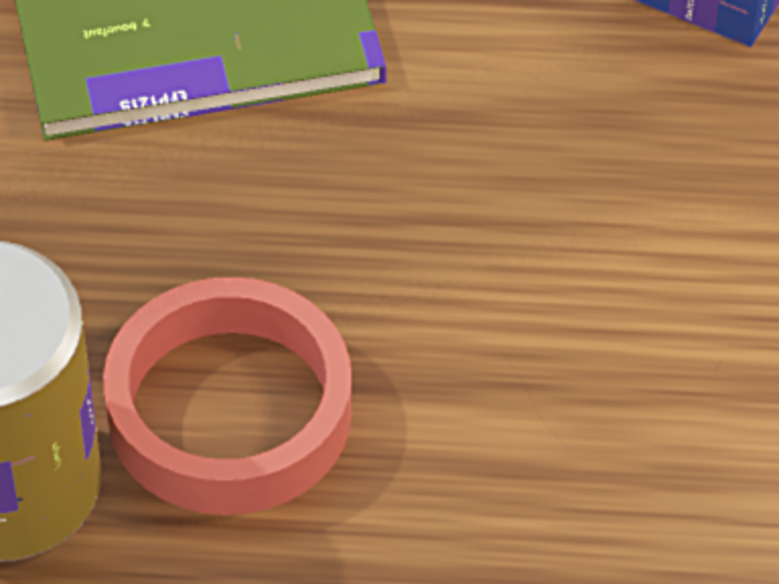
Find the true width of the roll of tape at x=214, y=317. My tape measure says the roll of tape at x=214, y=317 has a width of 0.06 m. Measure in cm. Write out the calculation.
Physical span ~ 6.0 cm, as given
No estimate is needed, so the answer is 6.0 cm.
